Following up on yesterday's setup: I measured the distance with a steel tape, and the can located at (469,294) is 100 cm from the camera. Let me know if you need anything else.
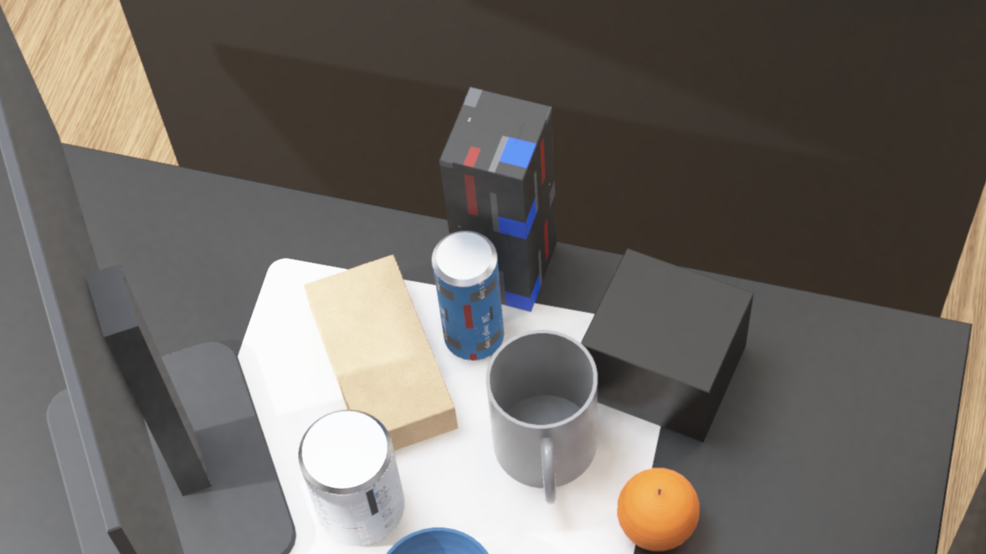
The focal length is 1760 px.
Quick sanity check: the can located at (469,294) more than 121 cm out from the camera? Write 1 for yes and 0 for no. 0
